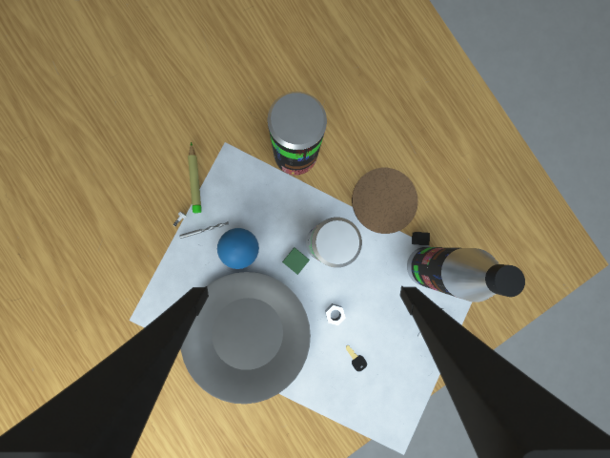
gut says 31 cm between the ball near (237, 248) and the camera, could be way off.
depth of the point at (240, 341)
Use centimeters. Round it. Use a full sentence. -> The range from the camera to the point at (240, 341) is 40 cm.
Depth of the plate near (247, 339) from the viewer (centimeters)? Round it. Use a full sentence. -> Relative to the camera, the plate near (247, 339) sits at a depth of 40 cm.
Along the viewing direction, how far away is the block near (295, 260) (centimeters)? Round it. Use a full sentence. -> Relative to the camera, the block near (295, 260) sits at a depth of 40 cm.
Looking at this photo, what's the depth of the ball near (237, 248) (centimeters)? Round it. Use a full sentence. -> Along the camera's viewing axis, the ball near (237, 248) is 36 cm out.
